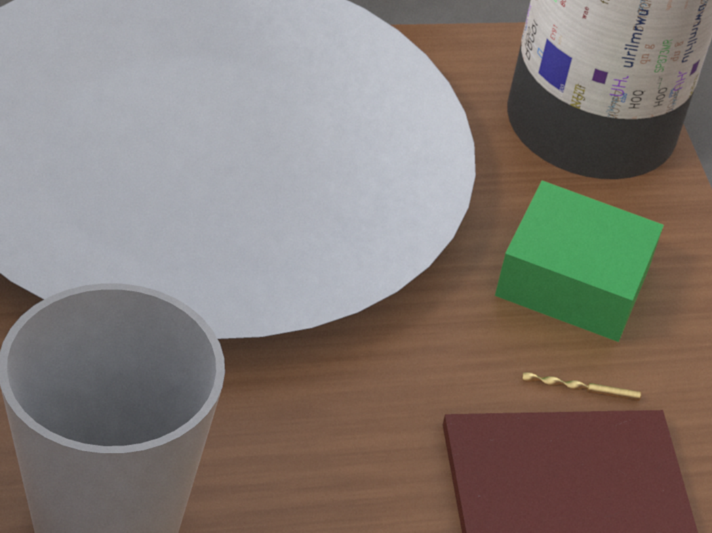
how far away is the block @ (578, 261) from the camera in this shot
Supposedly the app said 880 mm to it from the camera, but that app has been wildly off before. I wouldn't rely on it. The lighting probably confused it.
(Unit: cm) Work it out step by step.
Real span ≈ 6.1 cm
Opposite edges: (514, 236), (642, 283)
Apparent span = √((642 − 514)² + (283 − 236)²) = 136 px
Focal length ≈ 1840 px
Distance = focal length × real span ÷ apparent span = 1840 × 6.1 ÷ 136 = 82.5 cm
